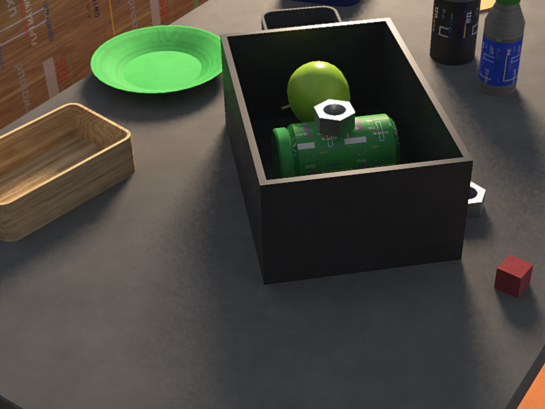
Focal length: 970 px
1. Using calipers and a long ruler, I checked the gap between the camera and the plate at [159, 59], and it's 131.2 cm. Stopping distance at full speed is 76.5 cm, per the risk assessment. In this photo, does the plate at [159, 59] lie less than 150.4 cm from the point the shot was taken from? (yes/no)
yes
